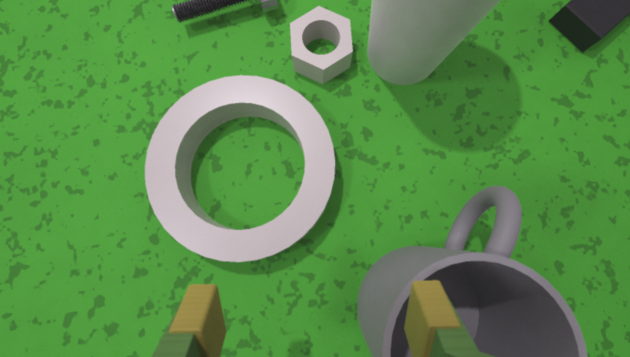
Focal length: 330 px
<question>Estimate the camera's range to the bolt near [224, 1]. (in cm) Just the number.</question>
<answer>21.9</answer>
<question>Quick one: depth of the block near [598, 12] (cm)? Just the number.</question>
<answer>21.3</answer>
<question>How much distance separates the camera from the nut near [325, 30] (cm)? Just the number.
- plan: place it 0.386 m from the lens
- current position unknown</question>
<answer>22.2</answer>
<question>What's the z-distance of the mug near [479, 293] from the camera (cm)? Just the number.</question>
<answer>19.3</answer>
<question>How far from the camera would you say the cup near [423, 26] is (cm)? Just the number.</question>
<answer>15.4</answer>
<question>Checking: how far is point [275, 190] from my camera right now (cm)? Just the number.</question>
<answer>21.4</answer>
